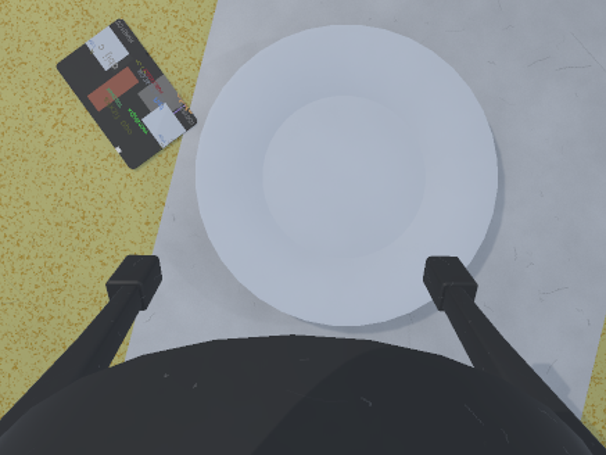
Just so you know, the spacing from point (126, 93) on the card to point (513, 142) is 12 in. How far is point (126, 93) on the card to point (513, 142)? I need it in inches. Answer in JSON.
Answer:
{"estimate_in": 12}
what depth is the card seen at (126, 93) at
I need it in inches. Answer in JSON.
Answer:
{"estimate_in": 12}
